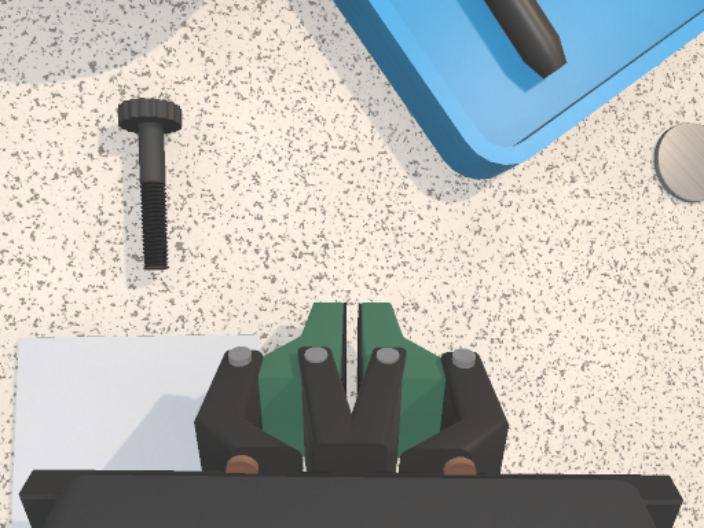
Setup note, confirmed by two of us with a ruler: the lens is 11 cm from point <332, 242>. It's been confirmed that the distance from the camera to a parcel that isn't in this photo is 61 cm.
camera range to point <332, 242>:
11 cm.
